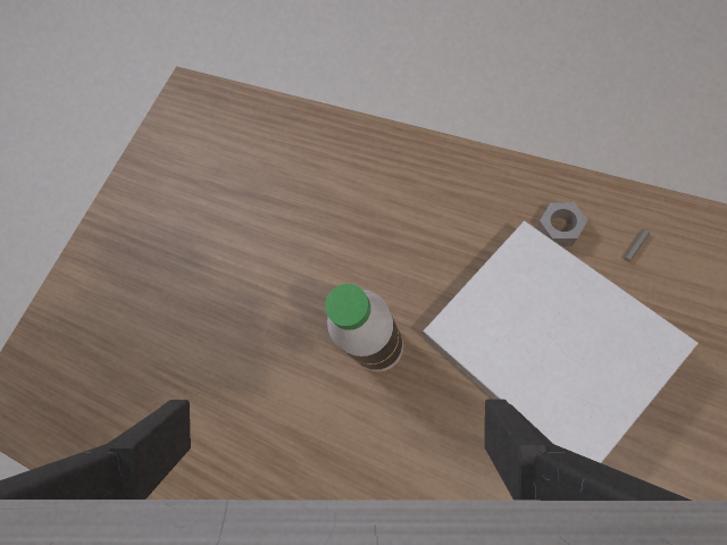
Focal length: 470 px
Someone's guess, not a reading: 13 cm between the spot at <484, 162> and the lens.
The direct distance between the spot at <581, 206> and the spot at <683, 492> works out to 26.8 cm.
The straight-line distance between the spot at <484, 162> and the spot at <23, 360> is 56 cm.
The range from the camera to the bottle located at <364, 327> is 33.6 cm.
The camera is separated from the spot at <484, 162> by 51.5 cm.
